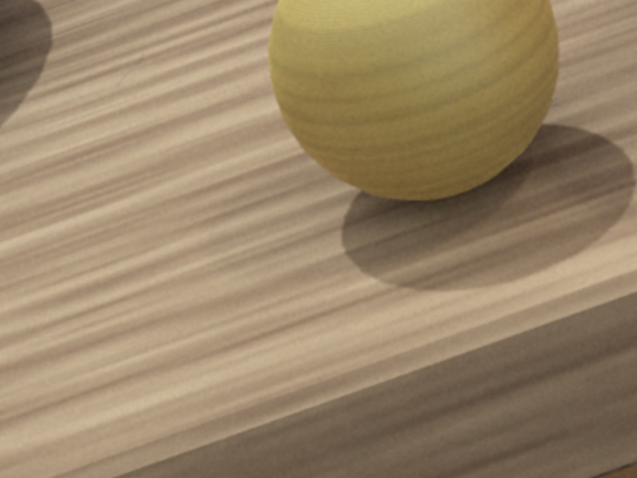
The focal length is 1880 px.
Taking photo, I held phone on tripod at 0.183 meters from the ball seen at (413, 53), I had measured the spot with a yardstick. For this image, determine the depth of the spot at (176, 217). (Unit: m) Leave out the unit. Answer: 0.218
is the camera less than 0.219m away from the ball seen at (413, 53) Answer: Yes.
